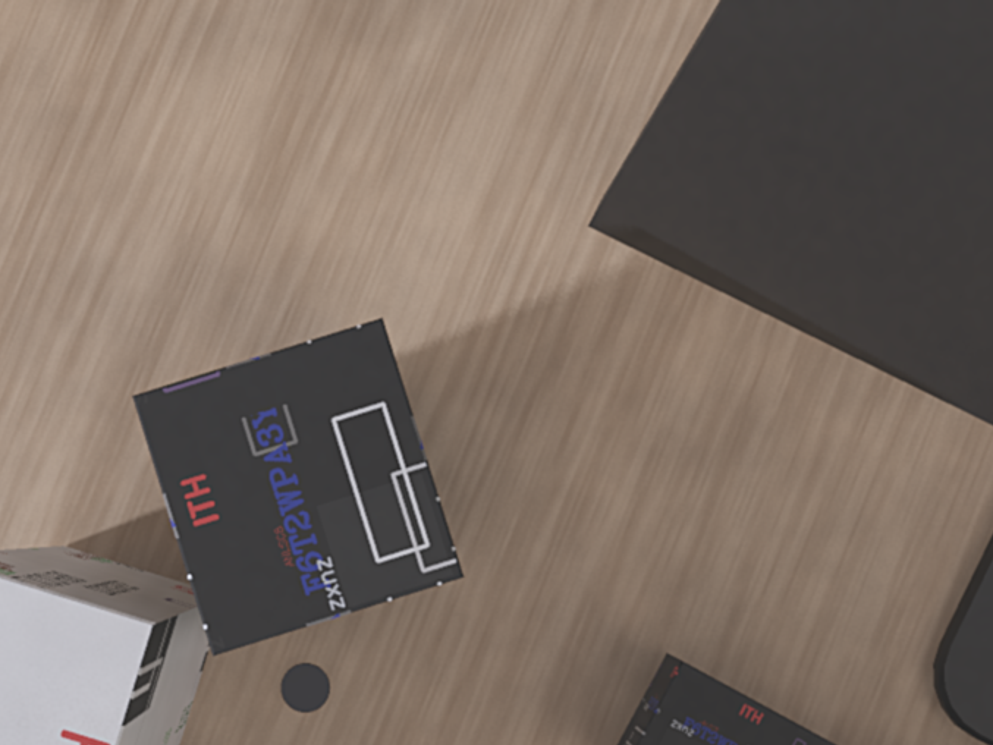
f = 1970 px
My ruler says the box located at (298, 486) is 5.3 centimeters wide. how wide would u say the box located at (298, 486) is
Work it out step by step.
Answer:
Physical span = 5.3 cm, as given
So the width is 5.3 cm.
